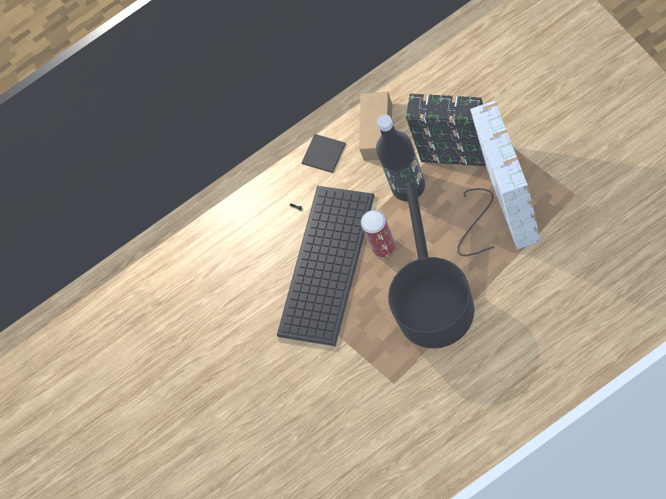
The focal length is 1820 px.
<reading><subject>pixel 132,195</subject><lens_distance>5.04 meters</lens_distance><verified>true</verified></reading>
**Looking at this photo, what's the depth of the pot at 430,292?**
It's 4.57 meters away.

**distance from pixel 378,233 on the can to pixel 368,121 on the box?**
Straight line: 0.37 meters.

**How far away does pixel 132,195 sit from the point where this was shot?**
5.04 meters, as you mentioned.

